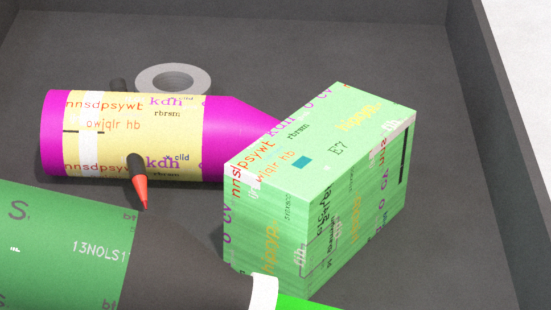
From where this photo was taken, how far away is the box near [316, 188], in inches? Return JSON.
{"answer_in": 22.5}
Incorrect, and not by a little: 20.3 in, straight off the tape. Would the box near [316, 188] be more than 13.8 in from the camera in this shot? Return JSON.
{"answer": true}
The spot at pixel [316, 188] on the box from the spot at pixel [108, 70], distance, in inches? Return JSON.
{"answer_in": 11.2}
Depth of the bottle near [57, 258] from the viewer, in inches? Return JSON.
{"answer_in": 17.7}
